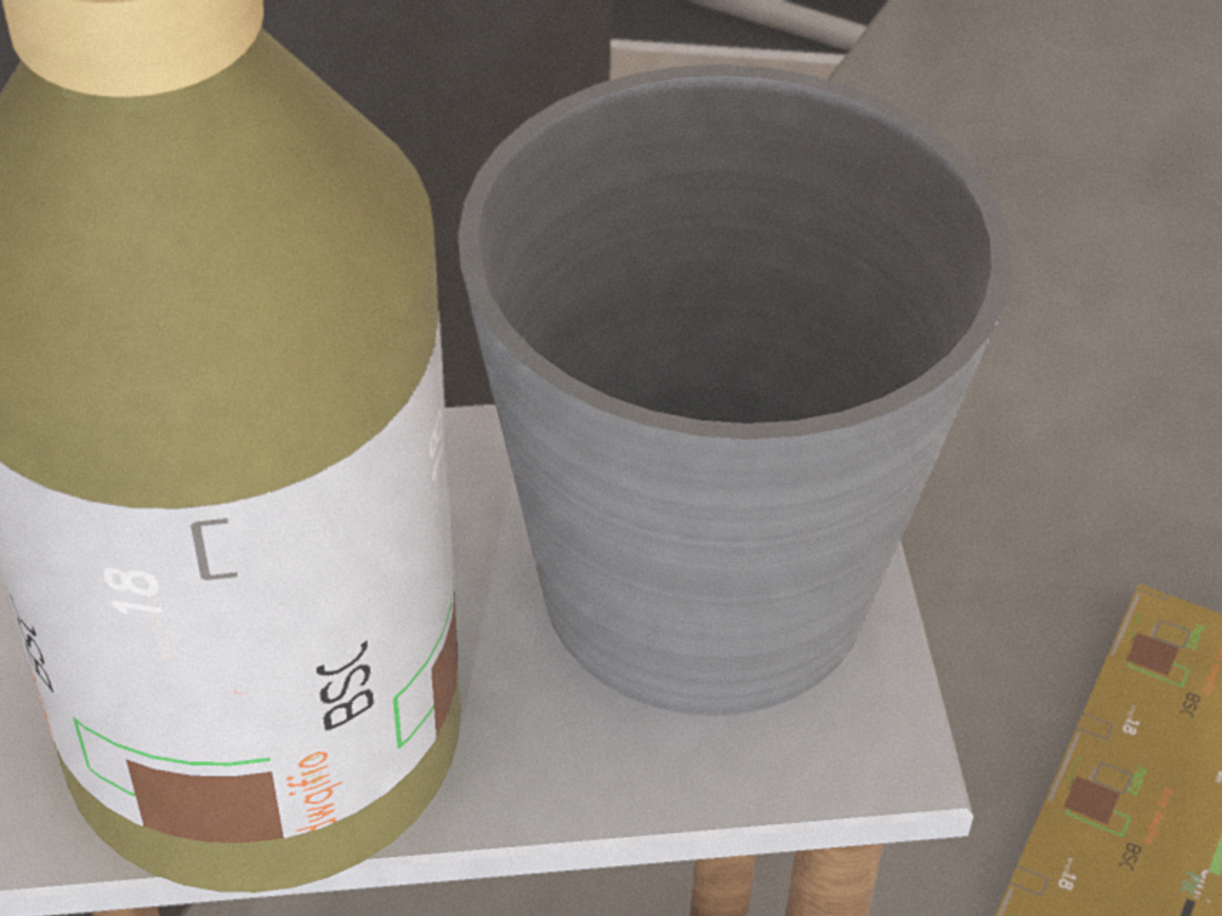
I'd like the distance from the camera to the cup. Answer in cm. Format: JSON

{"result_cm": 38.1}

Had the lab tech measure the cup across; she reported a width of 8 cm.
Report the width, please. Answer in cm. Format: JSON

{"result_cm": 8}

